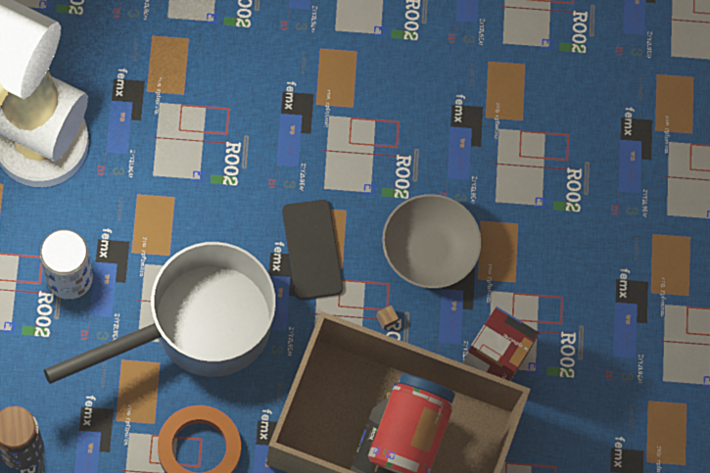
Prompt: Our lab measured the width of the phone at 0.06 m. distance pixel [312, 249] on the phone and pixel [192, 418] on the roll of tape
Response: approx. 0.27 m

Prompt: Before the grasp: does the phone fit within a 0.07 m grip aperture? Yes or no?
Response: yes

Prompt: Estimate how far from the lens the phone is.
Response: approx. 2.56 m

